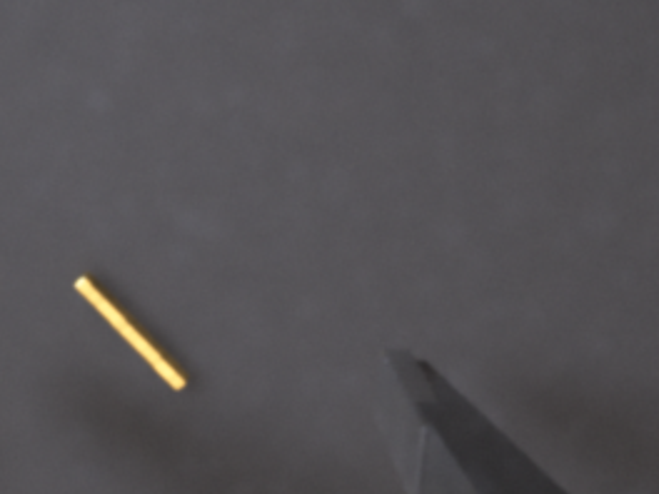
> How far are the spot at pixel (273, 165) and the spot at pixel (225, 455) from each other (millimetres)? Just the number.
66
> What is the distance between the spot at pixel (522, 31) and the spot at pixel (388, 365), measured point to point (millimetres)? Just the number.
72
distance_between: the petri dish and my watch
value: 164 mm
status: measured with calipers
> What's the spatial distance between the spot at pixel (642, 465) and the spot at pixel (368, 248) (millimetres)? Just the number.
83
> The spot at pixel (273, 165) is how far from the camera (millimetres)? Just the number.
150
